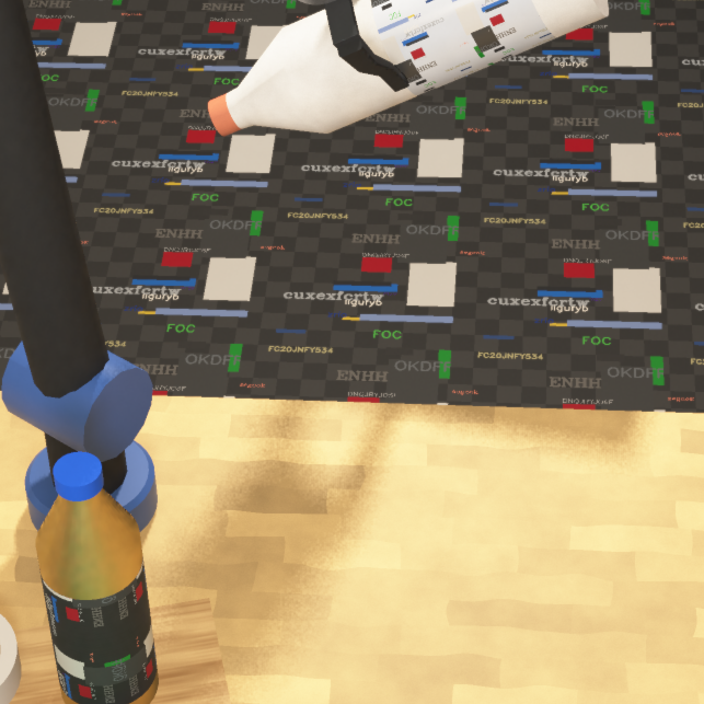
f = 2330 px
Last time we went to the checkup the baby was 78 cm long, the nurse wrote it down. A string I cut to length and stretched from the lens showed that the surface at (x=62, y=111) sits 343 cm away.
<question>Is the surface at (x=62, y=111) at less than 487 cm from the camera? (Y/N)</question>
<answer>Y</answer>
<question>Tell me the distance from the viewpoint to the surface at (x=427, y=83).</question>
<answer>The depth is 191 cm.</answer>
